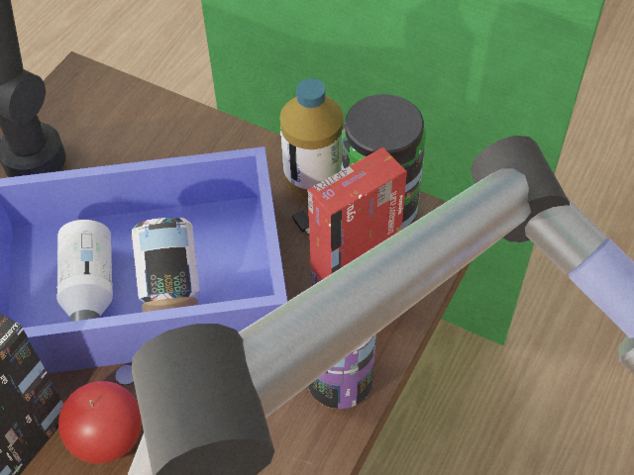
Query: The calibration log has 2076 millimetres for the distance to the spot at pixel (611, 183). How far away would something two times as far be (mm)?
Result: 4152 mm
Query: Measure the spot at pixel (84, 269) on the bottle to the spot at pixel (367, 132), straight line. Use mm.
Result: 317 mm
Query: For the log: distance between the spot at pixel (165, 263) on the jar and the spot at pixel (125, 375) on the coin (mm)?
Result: 124 mm
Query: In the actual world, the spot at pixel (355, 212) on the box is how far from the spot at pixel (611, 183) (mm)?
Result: 1324 mm
